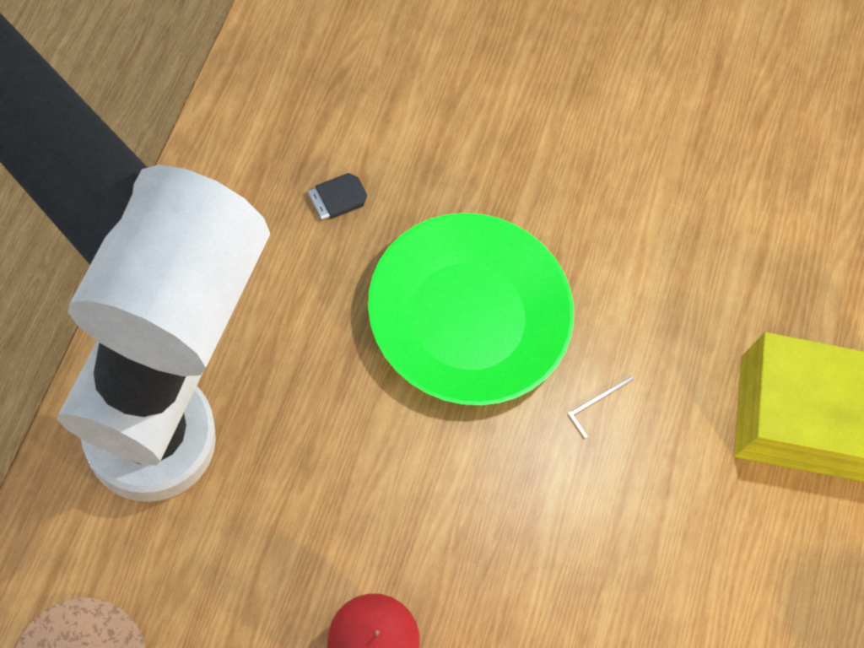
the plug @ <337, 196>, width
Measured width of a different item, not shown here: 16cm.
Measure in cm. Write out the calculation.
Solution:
Depth ≈ 107.6 cm
Edge pixels: (331, 179), (344, 212)
Apparent span = √((344 − 331)² + (212 − 179)²) = 35 px
Focal length ≈ 1300 px
True span = depth × apparent span ÷ focal length = 107.6 × 35 ÷ 1300 = 2.9 cm
